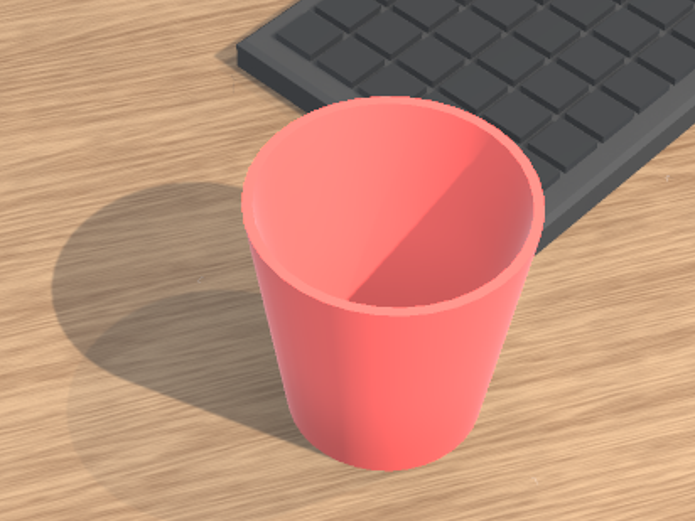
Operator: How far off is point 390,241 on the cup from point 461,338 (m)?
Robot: 0.075
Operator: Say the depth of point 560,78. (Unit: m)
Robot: 0.78
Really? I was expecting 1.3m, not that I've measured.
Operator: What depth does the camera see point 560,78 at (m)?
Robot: 0.78
